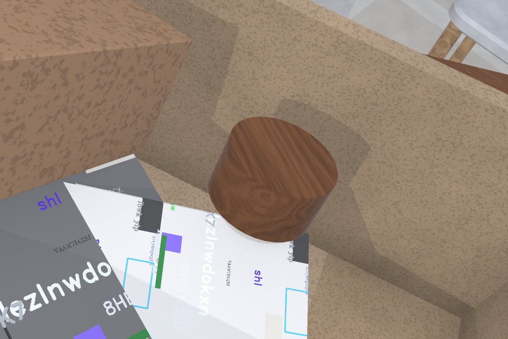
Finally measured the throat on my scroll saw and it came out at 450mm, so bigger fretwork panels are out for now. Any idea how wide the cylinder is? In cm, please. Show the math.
Distance ≈ 30.7 cm
Endpoints: (220, 154), (322, 205)
Size in pixels = sqrt((322 - 220)^2 + (205 - 154)^2) = 114 px
Focal length ≈ 690 px
Physical size = distance * size in pixels / focal length = 30.7 * 114 / 690 = 5.1 cm
